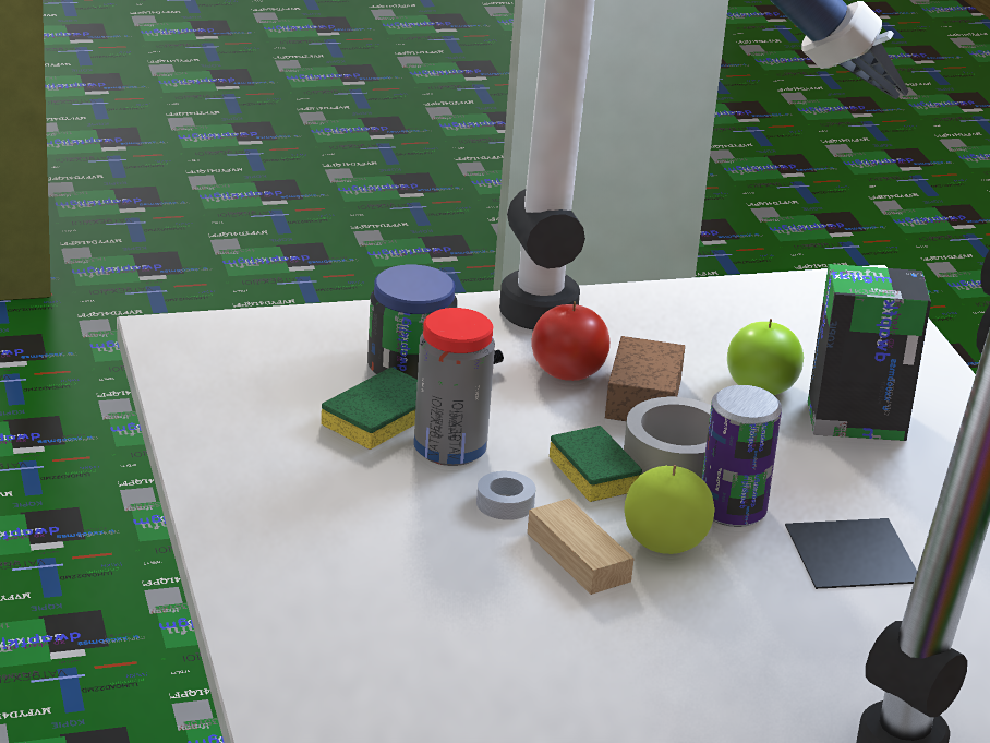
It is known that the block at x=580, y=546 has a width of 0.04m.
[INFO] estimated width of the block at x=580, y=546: 0.04m
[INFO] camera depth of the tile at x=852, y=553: 1.79m
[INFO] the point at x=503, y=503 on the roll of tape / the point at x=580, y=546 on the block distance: 0.08m
